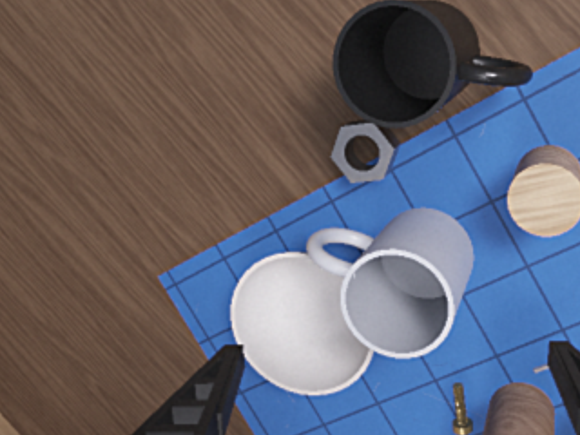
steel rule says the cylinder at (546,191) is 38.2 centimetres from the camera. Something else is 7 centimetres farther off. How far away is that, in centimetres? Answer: 45.2
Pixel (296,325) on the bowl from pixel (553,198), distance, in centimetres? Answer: 22.8
